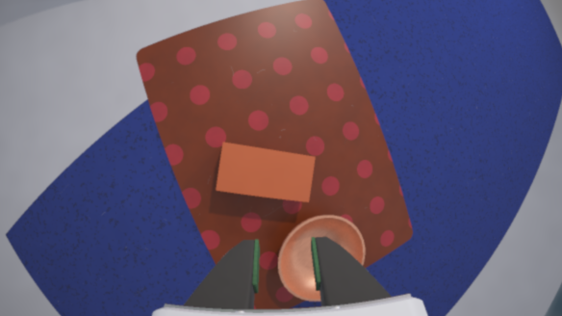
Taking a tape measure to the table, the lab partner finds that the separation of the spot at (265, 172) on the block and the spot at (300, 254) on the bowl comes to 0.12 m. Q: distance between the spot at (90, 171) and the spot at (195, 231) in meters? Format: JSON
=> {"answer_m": 0.154}
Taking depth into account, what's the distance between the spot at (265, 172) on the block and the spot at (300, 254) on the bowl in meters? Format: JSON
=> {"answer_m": 0.12}
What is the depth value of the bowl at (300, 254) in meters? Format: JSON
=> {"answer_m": 0.323}
